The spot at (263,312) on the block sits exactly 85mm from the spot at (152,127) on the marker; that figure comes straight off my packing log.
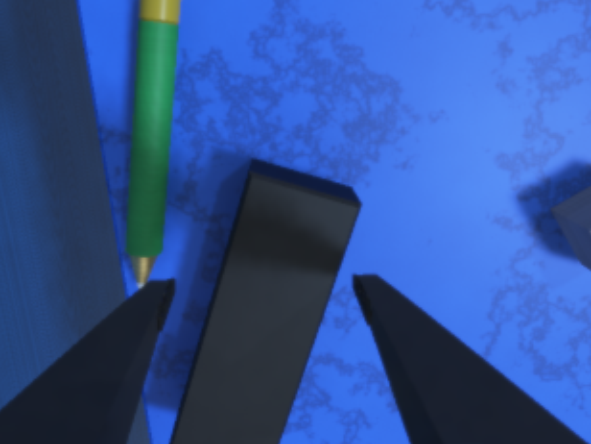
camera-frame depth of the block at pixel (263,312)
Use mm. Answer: The depth is 206mm.
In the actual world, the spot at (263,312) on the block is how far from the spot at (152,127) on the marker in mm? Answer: I get 85mm.
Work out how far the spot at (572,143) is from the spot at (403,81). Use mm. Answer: I get 77mm.
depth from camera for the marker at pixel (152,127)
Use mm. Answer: The camera is 194mm from the marker at pixel (152,127).
